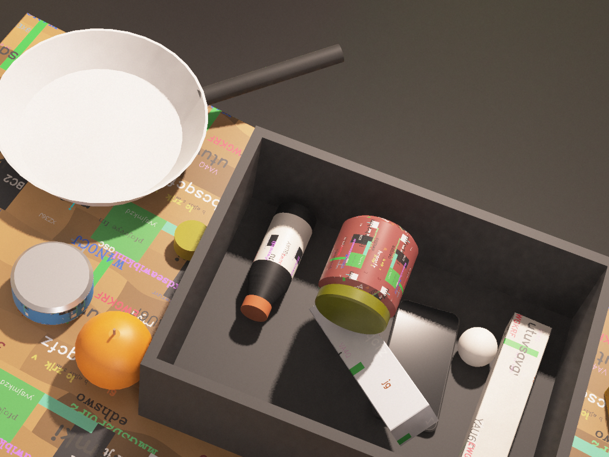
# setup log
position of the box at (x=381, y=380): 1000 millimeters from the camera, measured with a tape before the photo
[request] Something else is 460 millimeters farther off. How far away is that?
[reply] 1460 millimeters
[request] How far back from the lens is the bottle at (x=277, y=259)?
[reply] 1073 millimeters
